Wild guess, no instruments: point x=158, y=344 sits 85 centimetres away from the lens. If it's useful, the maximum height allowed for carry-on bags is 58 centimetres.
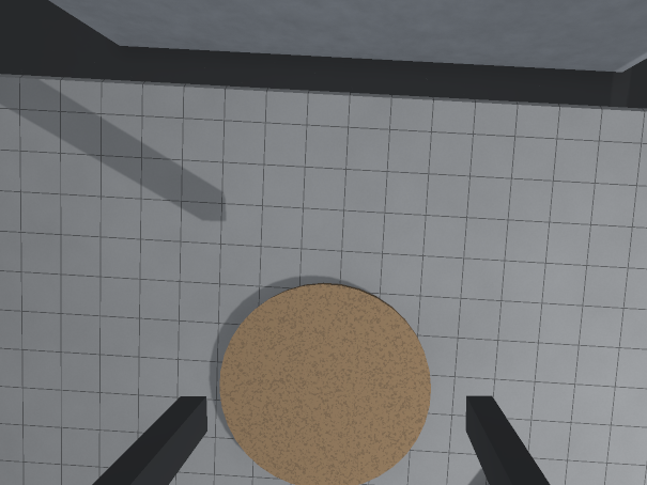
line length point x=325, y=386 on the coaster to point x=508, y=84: 92 centimetres
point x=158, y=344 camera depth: 21 centimetres
